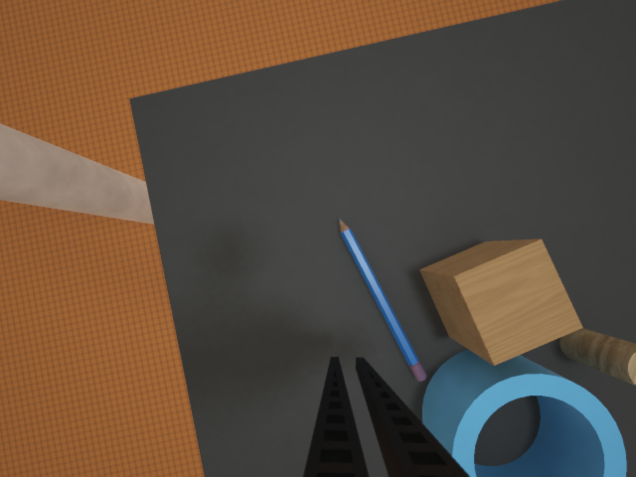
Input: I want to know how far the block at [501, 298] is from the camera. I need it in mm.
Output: ~169 millimeters
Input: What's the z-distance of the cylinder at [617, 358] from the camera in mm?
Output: ~183 millimeters
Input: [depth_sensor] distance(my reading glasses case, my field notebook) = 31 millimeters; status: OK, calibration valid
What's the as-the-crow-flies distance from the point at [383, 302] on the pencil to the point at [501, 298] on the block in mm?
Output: ~75 millimeters
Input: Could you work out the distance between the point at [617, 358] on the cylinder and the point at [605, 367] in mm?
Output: ~12 millimeters
